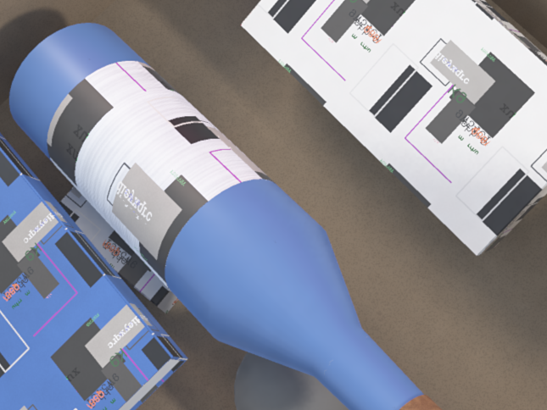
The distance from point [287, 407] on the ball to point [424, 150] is 15.3 cm.
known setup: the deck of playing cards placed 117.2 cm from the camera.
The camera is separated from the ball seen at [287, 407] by 65.5 cm.
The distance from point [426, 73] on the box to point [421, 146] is 3.9 cm.
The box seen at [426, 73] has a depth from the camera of 66.8 cm.
